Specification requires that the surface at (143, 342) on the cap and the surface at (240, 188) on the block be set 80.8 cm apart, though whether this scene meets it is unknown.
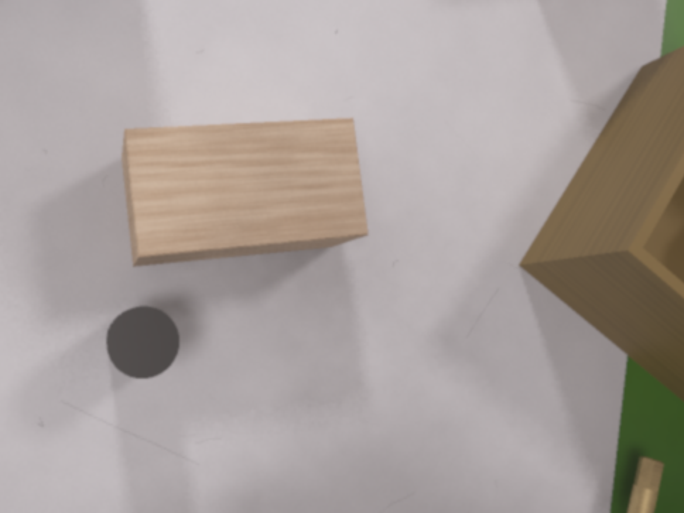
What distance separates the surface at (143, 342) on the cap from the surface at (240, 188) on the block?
4.8 cm

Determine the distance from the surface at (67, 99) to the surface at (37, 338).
7.2 cm

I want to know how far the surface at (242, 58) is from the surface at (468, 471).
15.5 cm

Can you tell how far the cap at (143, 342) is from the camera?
15.6 cm

